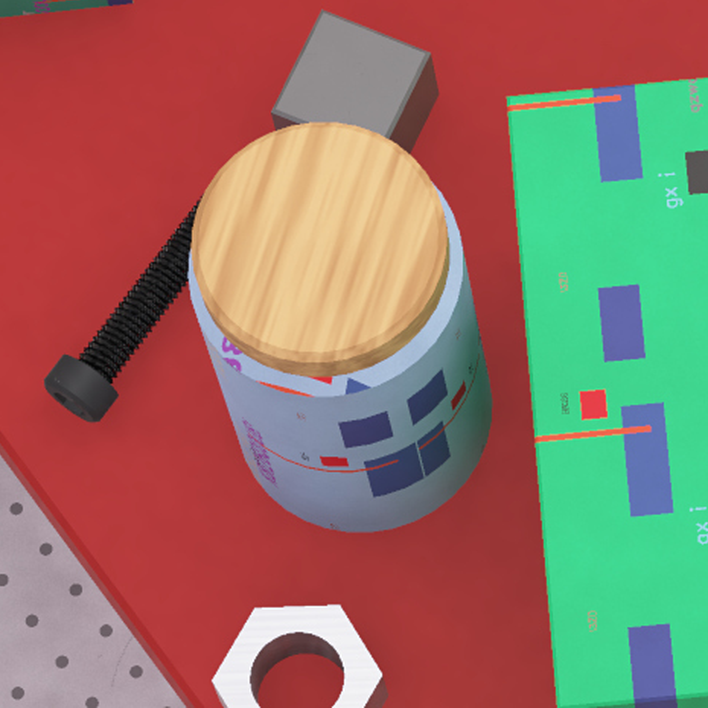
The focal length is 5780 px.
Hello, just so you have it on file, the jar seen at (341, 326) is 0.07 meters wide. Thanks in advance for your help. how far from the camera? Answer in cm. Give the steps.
Physical span ≈ 7.0 cm, as given
Endpoints: (215, 369), (469, 284)
Span in the image = sqrt((469 - 215)^2 + (369 - 284)^2) = 268 px
Depth = focal length * physical span / span in the image = 5780 * 7.0 / 268 = 151.0 cm
